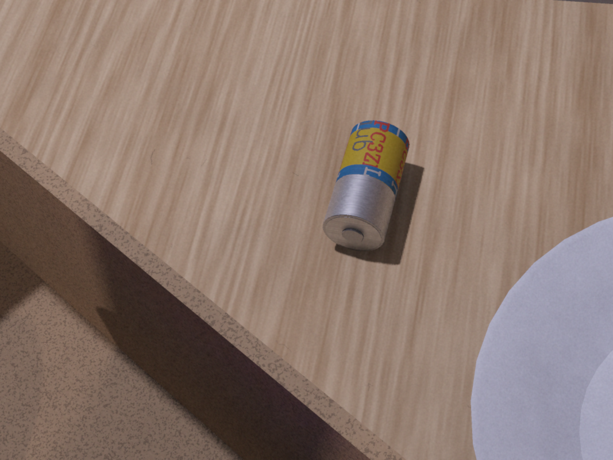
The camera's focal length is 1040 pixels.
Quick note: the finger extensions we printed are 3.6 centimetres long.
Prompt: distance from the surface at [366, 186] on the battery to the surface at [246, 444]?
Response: 11.9 centimetres

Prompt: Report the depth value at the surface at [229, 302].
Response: Close to 42.8 centimetres.

